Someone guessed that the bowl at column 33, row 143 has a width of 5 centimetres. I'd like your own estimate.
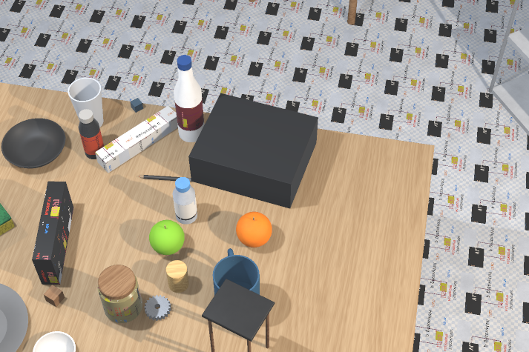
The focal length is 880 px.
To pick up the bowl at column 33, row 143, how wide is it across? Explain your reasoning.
Depth ≈ 196.2 cm
Edges: (1, 143), (64, 143)
Apparent size = 64 − 1 = 63 px
Actual size = depth × apparent size ÷ focal length = 196.2 × 63 ÷ 880 = 14.0 cm
